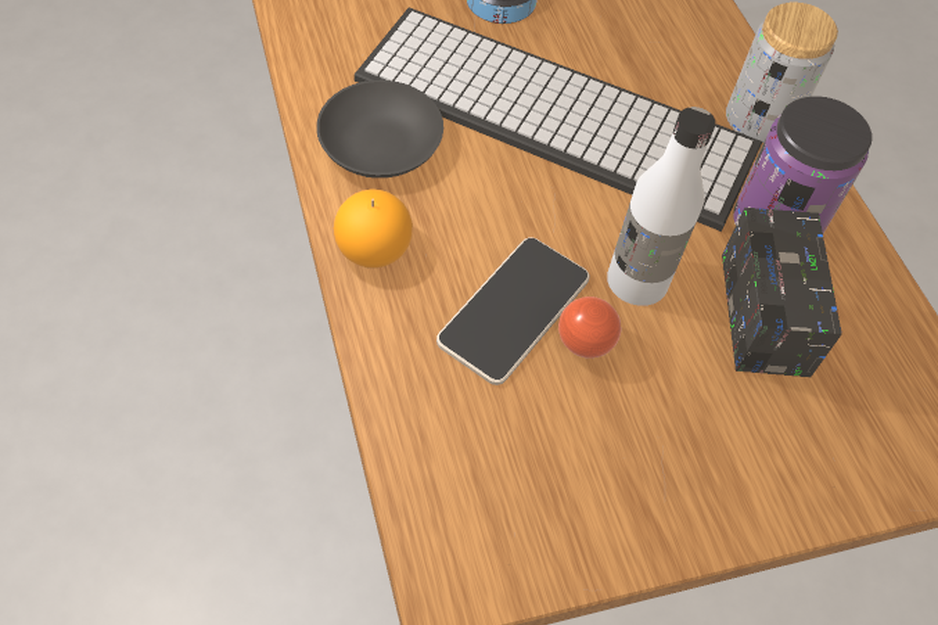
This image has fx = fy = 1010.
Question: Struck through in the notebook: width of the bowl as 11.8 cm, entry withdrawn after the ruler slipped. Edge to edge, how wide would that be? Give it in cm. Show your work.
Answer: Distance ≈ 108.4 cm
Edge pixels: (316, 129), (442, 129)
Size in the image = 442 − 316 = 126 px
Actual size = distance × size in the image / focal length = 108.4 × 126 / 1010 = 13.5 cm
